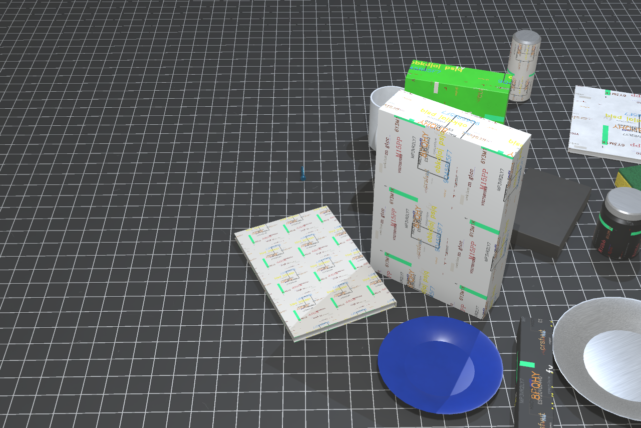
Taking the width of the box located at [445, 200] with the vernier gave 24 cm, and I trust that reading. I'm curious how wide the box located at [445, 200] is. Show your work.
Real span: about 24.0 cm (your figure)
No estimate is needed, so the answer is 24.0 cm.
